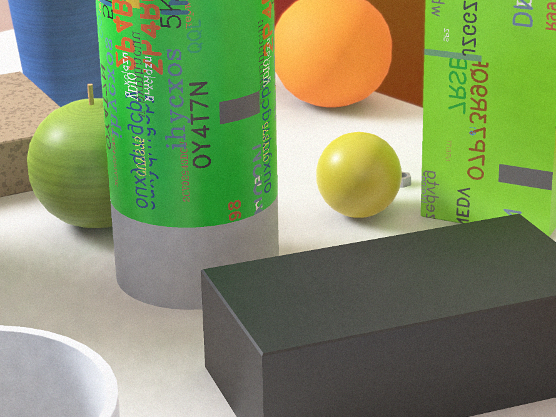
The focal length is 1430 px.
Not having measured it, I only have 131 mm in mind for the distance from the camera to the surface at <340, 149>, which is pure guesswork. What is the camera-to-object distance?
699 mm
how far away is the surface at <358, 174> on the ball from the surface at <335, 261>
128 mm
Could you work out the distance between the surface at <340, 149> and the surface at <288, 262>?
140 mm
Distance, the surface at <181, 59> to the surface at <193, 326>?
117 mm
